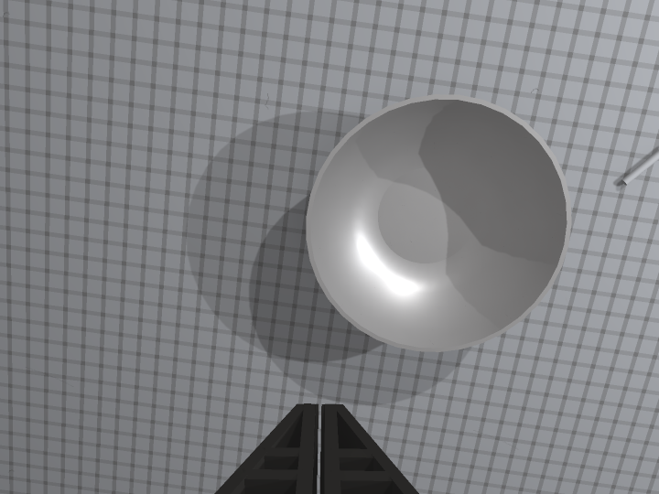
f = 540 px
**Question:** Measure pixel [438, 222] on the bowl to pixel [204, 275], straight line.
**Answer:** About 183 millimetres

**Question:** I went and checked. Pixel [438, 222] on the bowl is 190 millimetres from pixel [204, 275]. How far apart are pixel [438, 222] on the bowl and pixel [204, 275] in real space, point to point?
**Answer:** 190 millimetres

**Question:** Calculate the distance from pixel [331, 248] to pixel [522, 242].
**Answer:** About 139 millimetres

